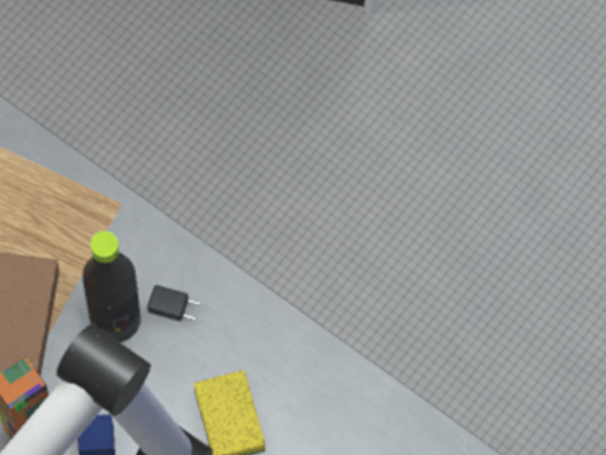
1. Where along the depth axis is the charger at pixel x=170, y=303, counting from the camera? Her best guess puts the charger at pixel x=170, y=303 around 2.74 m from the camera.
2.89 m
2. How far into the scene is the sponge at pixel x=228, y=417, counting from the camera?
2.83 m
